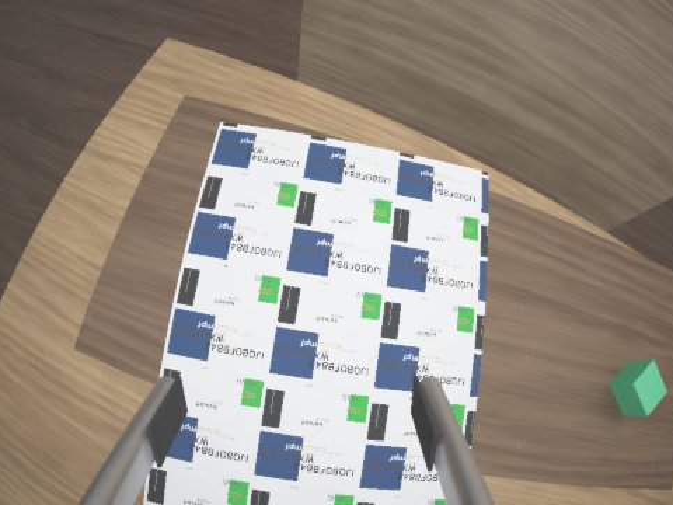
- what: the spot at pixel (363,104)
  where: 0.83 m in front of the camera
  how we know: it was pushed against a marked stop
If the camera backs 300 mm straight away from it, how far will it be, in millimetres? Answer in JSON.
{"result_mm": 1130}
